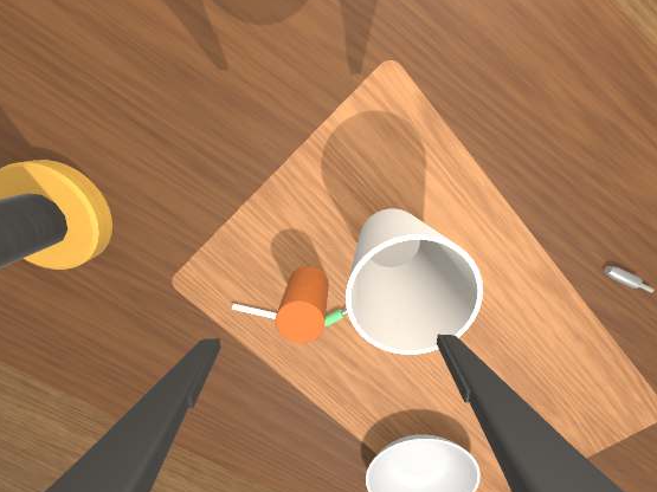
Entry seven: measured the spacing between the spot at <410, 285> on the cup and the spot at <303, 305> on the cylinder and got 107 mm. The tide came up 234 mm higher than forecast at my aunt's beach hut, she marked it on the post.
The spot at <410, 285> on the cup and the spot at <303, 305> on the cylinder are 107 mm apart.
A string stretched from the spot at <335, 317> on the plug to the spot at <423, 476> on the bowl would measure 297 mm.
